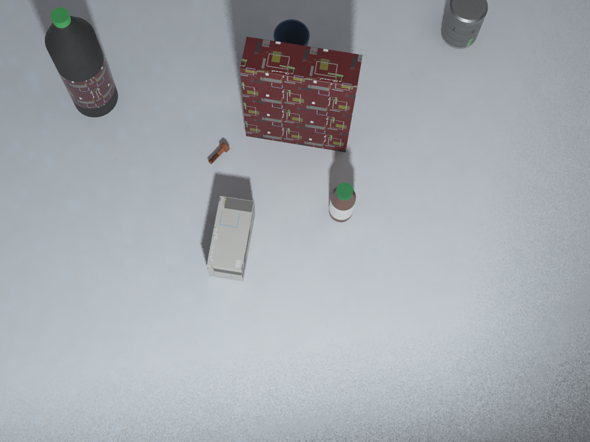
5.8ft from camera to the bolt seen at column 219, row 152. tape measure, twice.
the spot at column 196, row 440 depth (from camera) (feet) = 5.3
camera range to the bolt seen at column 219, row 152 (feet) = 5.8
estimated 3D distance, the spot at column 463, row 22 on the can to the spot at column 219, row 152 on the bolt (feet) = 1.8
